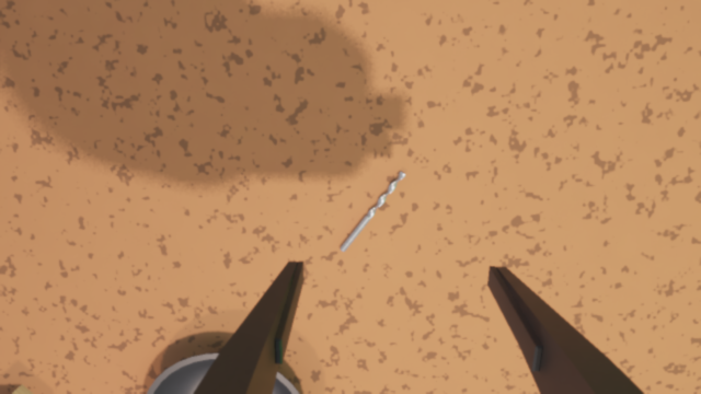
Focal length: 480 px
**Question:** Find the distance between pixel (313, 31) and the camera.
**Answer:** Roughly 213 mm.

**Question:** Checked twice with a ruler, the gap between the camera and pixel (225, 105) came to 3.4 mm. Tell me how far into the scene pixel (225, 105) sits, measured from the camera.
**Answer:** It looks closer to 223 mm, so I'd double-check that 3.4 mm.

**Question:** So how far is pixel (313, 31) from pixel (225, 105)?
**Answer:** I'd say 53 mm.

